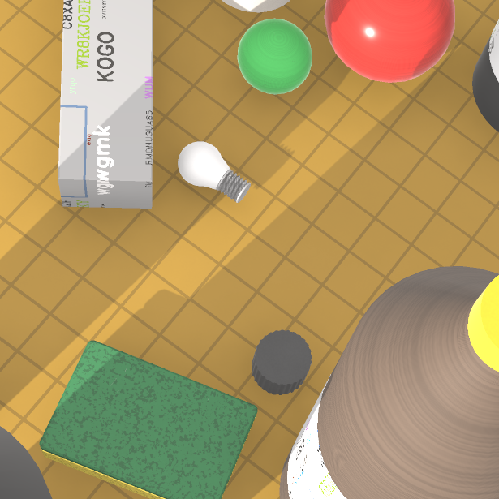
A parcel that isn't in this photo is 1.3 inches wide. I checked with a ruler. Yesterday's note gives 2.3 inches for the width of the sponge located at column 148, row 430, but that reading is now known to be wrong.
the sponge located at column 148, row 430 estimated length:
3.7 inches
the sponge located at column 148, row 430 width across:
2.5 inches
